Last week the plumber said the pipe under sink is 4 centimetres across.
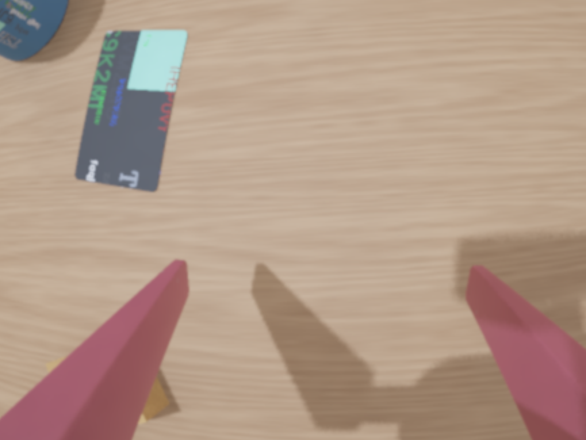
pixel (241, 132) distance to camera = 20.6 centimetres
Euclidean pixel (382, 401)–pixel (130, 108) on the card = 19.1 centimetres
